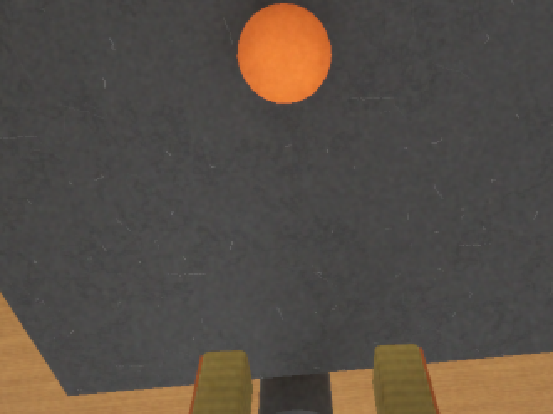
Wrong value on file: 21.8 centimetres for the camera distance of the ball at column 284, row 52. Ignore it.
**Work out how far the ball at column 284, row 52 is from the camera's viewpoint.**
25.3 centimetres

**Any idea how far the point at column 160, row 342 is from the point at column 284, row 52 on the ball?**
32.8 centimetres

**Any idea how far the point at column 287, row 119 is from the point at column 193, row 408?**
26.1 centimetres

